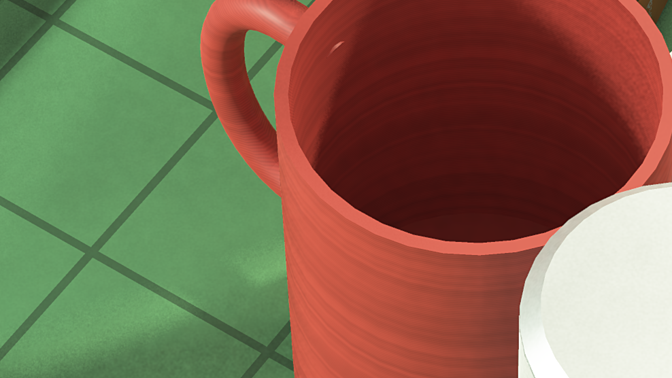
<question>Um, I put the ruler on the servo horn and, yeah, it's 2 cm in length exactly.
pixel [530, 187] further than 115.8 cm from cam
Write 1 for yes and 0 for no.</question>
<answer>0</answer>
